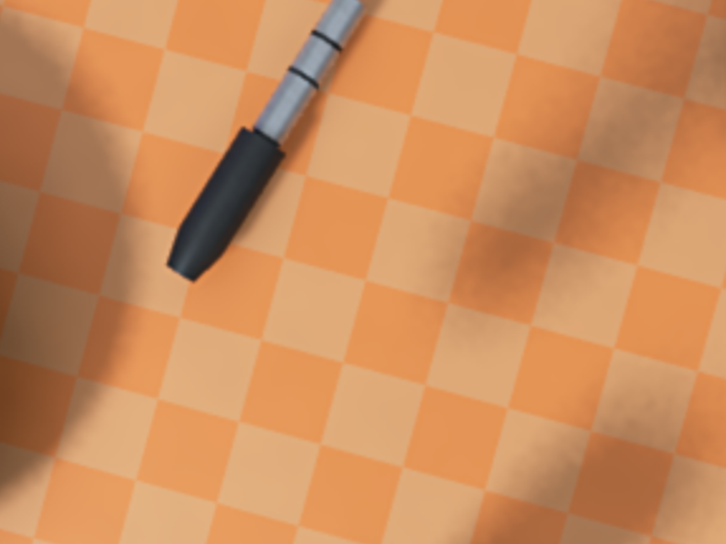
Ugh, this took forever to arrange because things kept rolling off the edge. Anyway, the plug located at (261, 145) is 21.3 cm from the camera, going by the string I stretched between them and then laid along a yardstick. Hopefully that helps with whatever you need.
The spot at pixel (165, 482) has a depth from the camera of 22.1 cm.
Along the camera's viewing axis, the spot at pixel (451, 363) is 22.1 cm out.
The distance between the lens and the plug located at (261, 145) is 21.3 cm.
